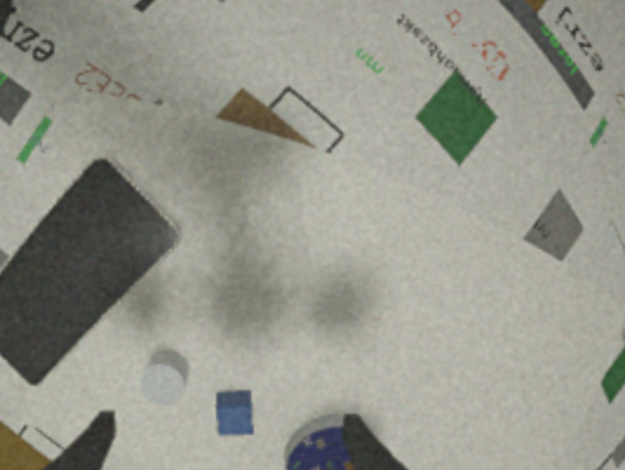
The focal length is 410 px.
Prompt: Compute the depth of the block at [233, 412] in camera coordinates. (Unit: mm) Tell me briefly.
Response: Approximately 219 millimeters.

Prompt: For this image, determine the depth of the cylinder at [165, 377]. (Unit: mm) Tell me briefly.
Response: It's roughly 207 millimeters from the lens.

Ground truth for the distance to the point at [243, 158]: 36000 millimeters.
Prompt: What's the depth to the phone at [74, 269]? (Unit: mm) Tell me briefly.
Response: 207 millimeters from the camera.

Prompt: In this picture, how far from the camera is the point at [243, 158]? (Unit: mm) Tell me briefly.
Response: That 36000 millimeters doesn't fit this picture. I'd estimate 228 millimeters.

